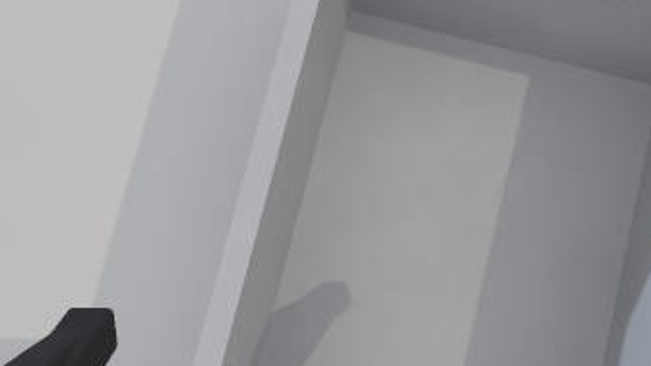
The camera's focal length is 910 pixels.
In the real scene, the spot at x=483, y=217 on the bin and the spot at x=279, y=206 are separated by 7.4 cm, point to point.
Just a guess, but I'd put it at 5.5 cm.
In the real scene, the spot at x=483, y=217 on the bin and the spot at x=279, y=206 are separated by 7.4 cm, point to point.
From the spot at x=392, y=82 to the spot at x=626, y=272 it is 9.1 cm.
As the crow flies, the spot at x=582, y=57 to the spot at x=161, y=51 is 12.8 cm.
